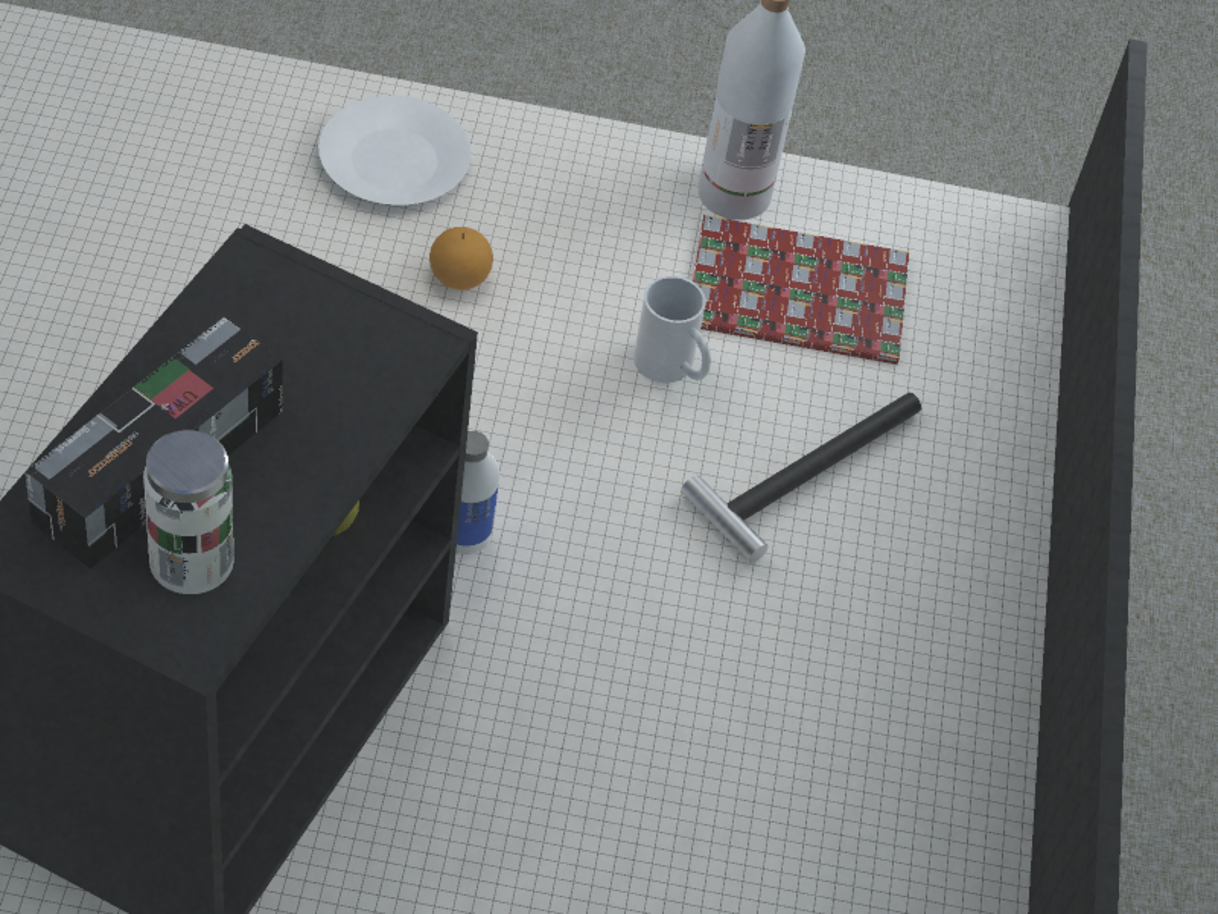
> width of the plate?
roughly 0.18m
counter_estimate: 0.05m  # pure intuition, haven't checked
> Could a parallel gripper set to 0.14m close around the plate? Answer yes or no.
no
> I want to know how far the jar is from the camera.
roughly 1.83m
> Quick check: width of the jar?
roughly 0.06m
